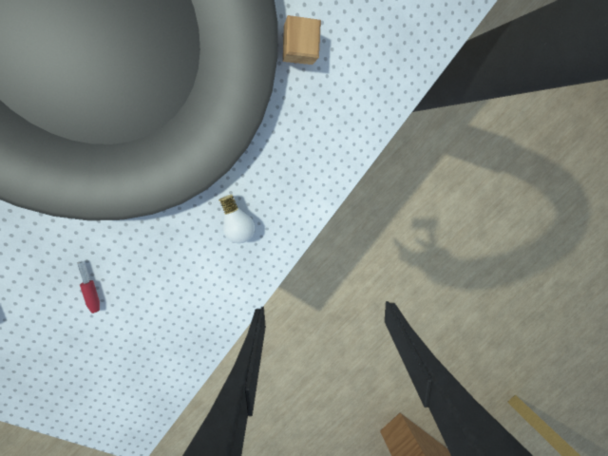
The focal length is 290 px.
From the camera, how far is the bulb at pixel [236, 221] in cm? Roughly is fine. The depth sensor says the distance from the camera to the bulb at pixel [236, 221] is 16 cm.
16 cm
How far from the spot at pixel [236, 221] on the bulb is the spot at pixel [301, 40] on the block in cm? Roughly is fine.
10 cm
